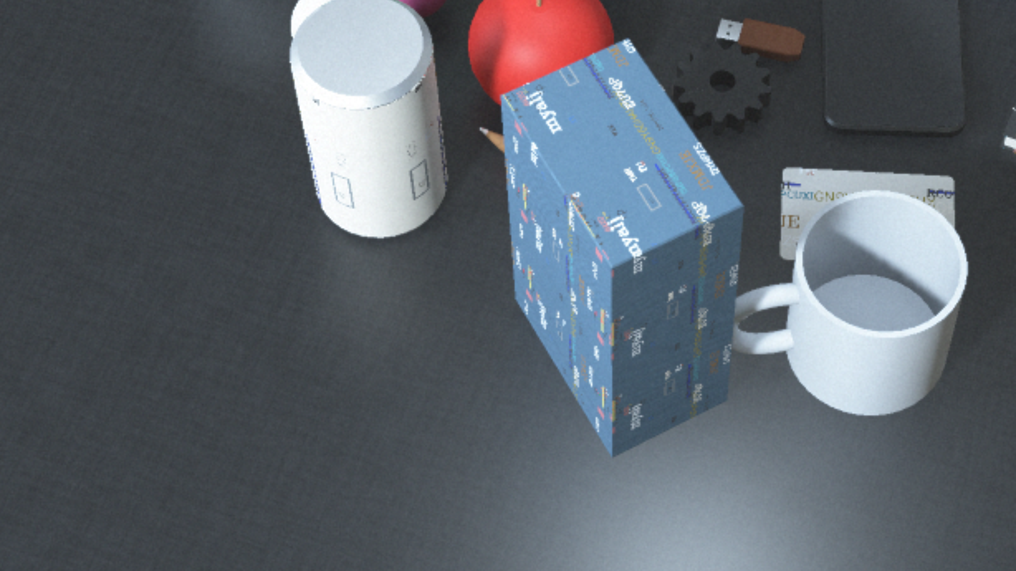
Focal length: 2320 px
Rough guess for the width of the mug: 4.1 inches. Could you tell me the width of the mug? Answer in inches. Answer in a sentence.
The physical width of the mug comes out to 3.2 inches.
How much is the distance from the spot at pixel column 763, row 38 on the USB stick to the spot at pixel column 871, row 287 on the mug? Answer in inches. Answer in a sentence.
Measured in 3D, the distance from the spot at pixel column 763, row 38 on the USB stick to the spot at pixel column 871, row 287 on the mug is 6.1 inches.
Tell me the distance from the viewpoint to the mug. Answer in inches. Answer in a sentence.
The mug has a depth from the camera of 44.6 inches.
